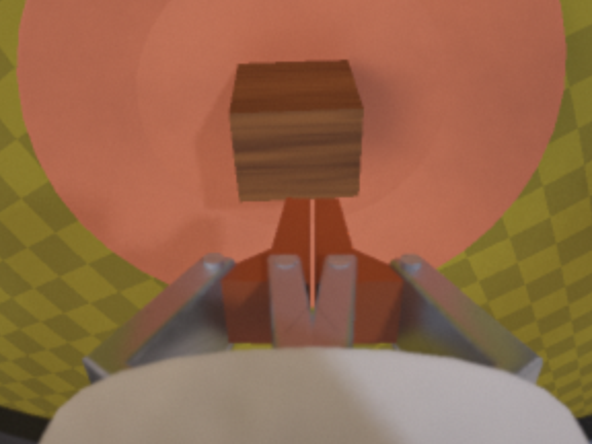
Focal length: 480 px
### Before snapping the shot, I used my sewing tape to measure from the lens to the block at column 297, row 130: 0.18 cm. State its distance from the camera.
It looks closer to 0.18 metres, so I'd double-check that 0.18 cm.

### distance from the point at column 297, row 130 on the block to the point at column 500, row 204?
approx 0.137 metres

